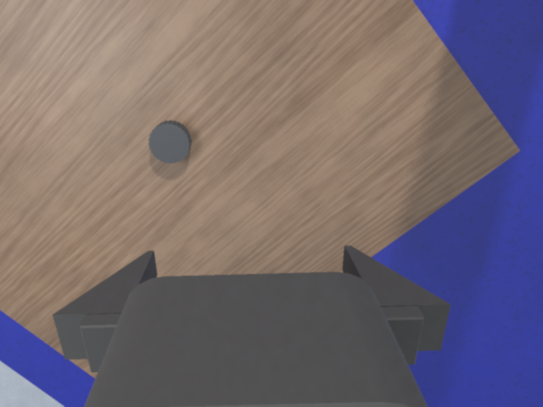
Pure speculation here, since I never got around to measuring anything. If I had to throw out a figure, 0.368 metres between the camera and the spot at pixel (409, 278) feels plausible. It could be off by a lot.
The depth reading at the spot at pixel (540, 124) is 0.334 metres.
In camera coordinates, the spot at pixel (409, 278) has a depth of 0.386 metres.
